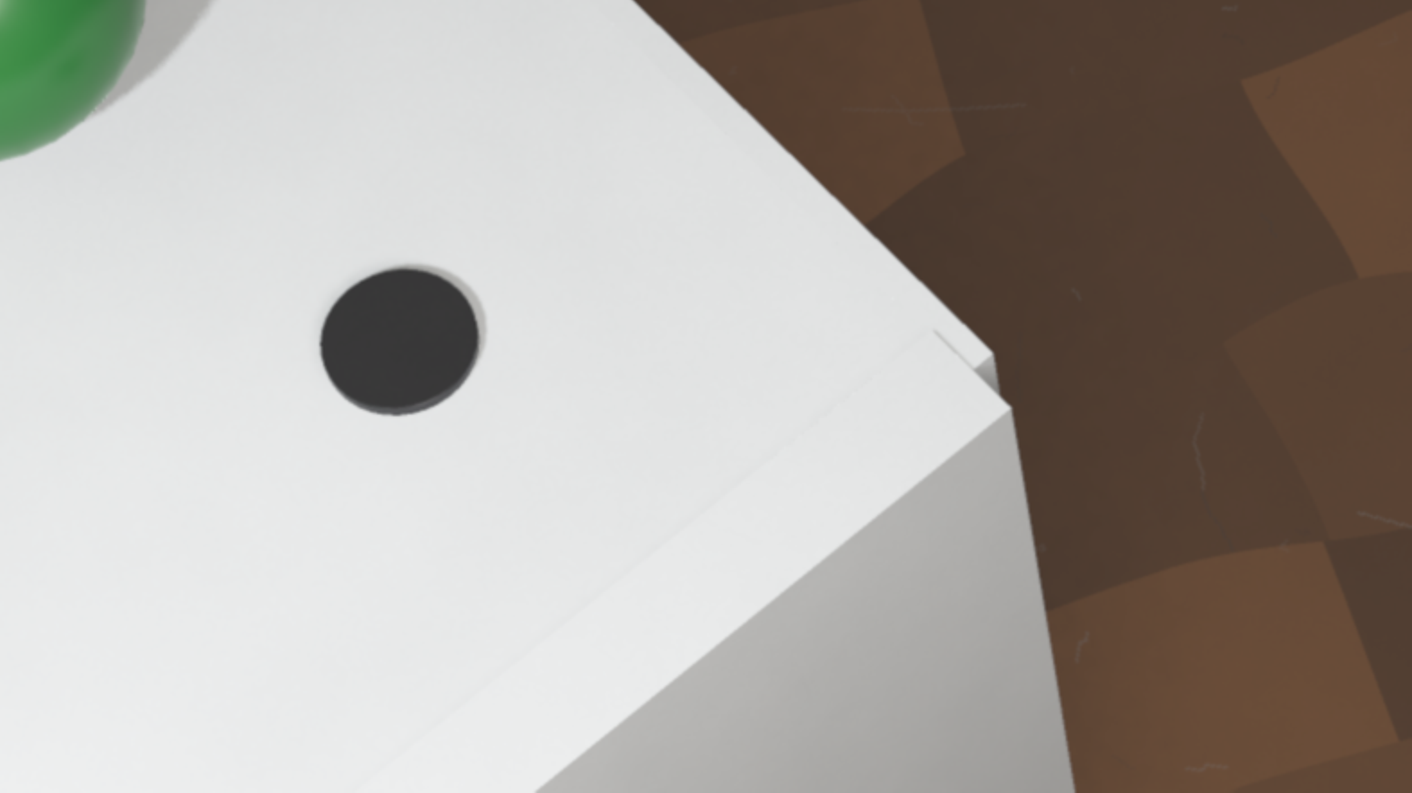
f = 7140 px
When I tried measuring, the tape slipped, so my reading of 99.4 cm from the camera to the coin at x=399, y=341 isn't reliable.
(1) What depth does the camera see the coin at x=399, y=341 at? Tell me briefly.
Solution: In camera coordinates, the coin at x=399, y=341 has a depth of 89.2 cm.
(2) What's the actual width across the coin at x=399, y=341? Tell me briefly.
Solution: Edge to edge, the coin at x=399, y=341 spans 2 cm.
